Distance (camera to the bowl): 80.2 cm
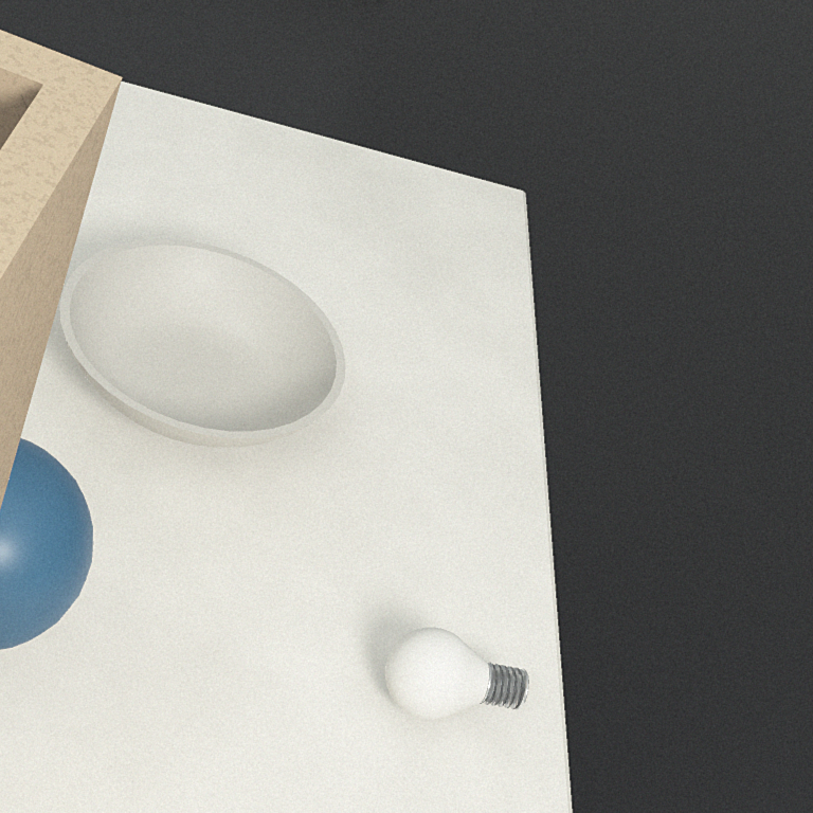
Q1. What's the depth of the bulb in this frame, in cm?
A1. 68.2cm

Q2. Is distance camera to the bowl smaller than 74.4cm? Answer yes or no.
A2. no

